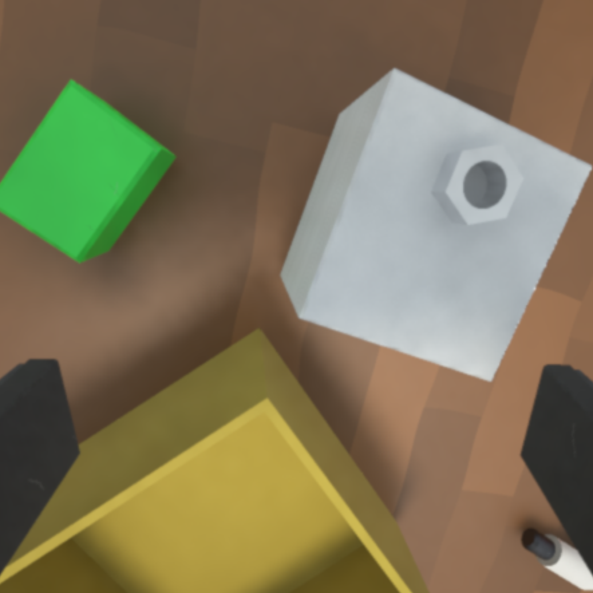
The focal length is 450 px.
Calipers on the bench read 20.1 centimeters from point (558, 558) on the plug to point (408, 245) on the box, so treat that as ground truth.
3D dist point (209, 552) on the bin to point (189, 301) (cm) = 11.6
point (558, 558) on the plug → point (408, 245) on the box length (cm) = 20.1
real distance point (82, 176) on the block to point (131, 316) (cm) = 6.2
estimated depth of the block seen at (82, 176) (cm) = 13.8
